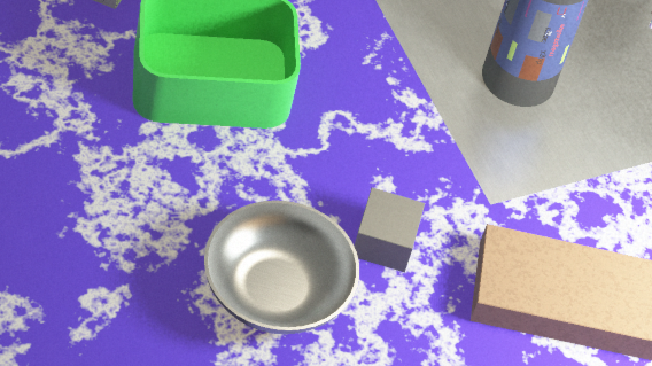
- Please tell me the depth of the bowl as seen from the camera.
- The camera is 1.68 metres from the bowl.
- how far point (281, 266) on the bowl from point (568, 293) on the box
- approx 0.26 metres
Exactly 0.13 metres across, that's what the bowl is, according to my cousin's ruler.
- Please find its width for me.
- It's 0.13 metres, as stated.
